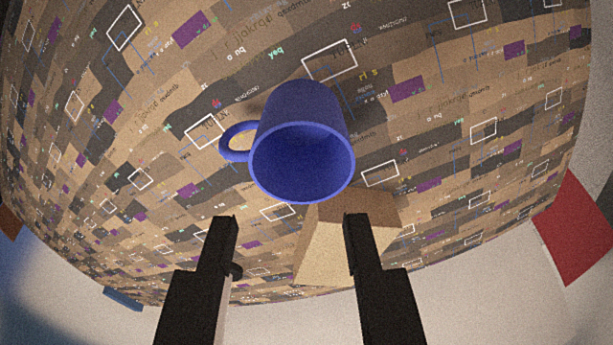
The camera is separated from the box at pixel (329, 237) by 290 mm.
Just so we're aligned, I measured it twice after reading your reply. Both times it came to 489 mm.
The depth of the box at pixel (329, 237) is 489 mm.
